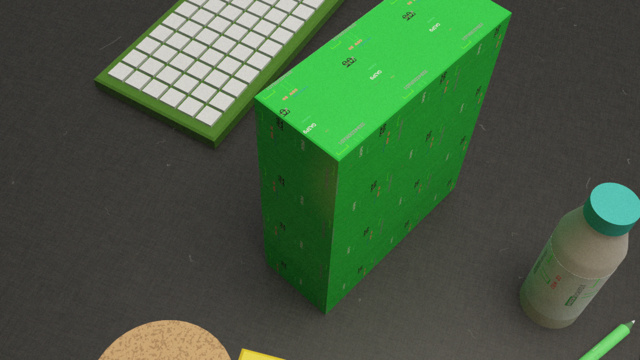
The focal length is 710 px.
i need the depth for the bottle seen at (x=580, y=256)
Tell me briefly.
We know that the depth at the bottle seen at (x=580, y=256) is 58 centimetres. The distance from the camera to the bottle seen at (x=580, y=256) is 58 centimetres.
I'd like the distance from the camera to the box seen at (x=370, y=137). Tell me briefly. The box seen at (x=370, y=137) has a depth from the camera of 49.5 centimetres.
